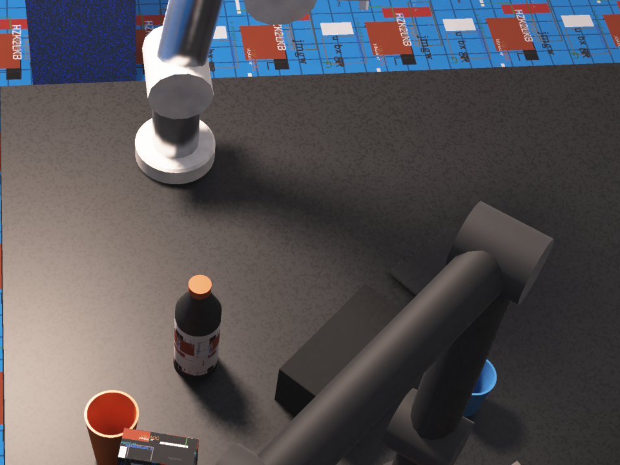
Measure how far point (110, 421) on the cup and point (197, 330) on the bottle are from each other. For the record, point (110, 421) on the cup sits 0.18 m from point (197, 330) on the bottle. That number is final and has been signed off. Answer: 0.18 m
